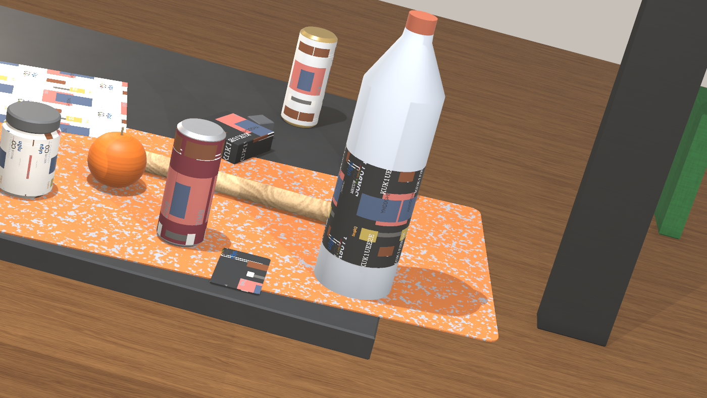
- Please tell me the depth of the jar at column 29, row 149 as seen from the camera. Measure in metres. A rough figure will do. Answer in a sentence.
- The distance from the camera to the jar at column 29, row 149 is 1.4m.
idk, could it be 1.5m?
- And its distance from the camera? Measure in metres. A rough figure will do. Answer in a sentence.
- Measured from the camera, the jar at column 29, row 149 is 1.4m away.
